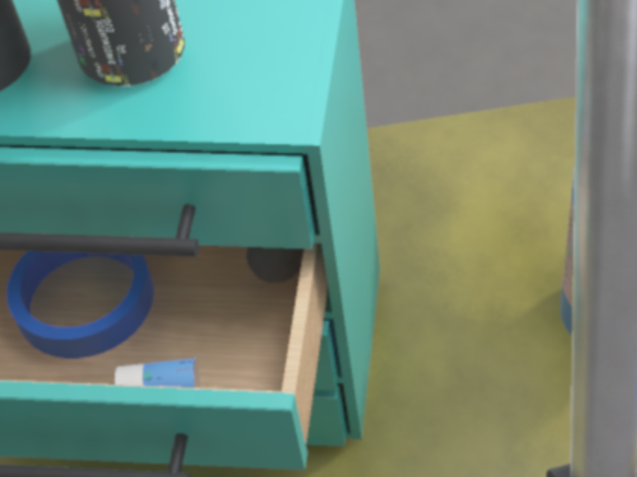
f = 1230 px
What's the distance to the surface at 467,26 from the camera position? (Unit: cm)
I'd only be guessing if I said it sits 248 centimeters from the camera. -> 215.3 cm
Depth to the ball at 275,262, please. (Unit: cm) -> 83.7 cm
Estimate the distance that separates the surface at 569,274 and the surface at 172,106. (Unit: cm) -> 39.1 cm
